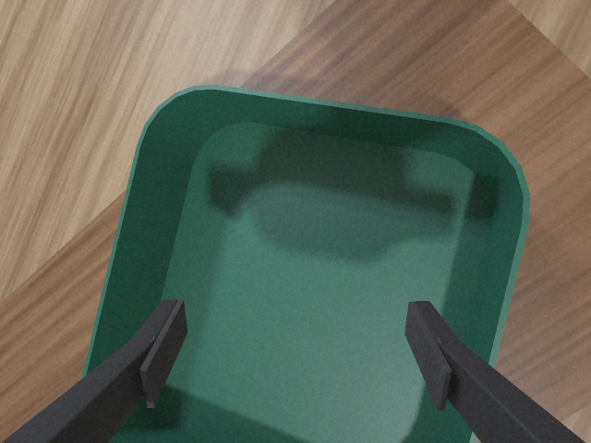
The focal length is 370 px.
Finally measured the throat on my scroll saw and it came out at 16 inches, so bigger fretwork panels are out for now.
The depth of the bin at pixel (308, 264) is 8 inches.
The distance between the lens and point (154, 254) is 9 inches.
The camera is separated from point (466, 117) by 8 inches.
